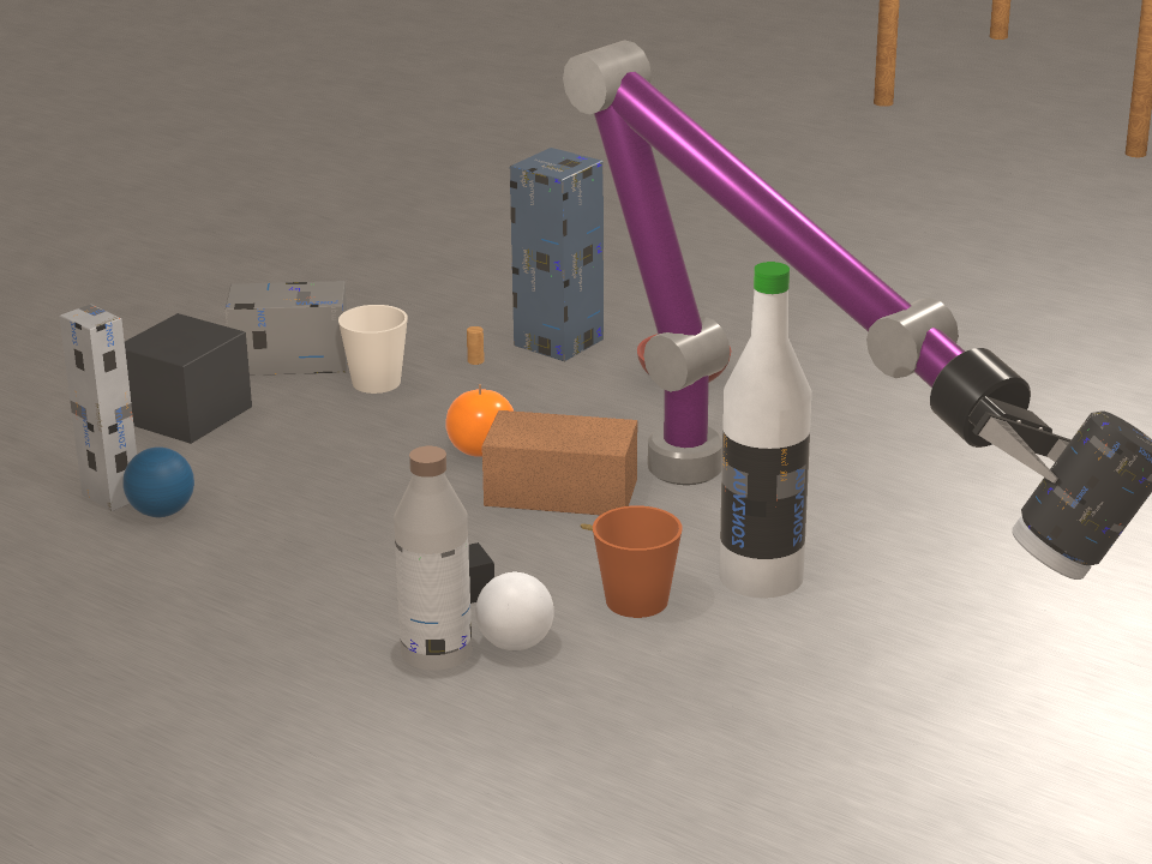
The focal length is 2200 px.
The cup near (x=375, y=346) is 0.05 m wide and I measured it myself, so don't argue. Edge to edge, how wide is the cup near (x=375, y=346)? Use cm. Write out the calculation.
True size ≈ 5.0 cm, as given
No estimate is needed, so the answer is 5.0 cm.
